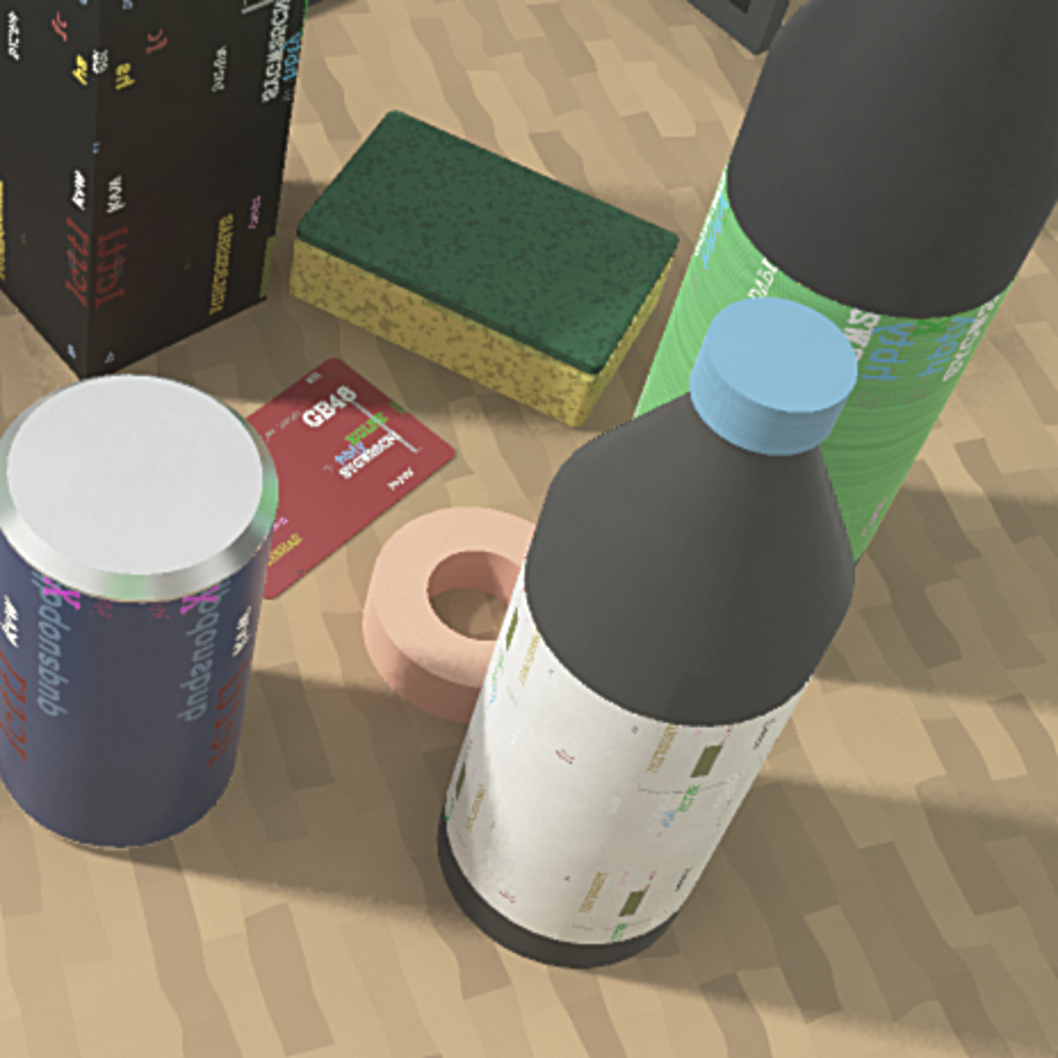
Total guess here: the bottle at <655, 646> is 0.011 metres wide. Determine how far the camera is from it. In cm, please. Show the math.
Real size ≈ 6.7 cm
Edge pixels: (528, 556), (796, 704)
Size in the image = √((796 − 528)² + (704 − 556)²) = 306 px
Focal length ≈ 2030 px
Distance = focal length × real size / size in the image = 2030 × 6.7 / 306 = 44.4 cm
